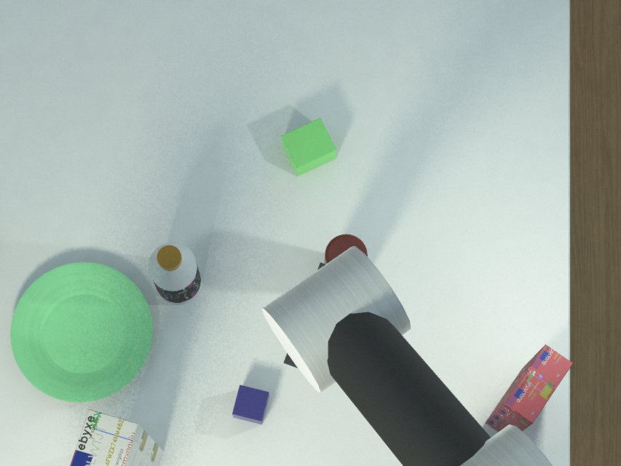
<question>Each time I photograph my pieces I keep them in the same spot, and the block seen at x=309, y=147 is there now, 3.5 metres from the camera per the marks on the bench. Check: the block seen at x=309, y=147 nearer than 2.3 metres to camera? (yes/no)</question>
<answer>No</answer>
